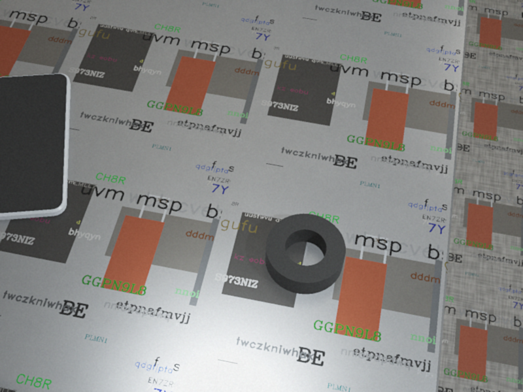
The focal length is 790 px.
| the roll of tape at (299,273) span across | 61mm |
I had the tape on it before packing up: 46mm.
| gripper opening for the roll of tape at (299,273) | 46mm |
